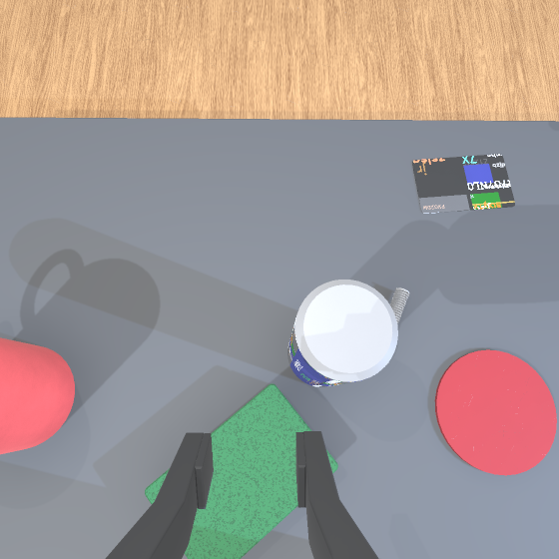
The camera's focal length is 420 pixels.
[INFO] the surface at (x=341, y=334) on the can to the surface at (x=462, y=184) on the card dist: 24.8 cm
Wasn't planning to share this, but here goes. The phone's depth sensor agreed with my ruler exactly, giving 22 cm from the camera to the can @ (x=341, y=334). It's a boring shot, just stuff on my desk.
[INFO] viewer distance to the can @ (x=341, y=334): 22 cm
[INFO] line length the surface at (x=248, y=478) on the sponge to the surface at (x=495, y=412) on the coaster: 20.6 cm
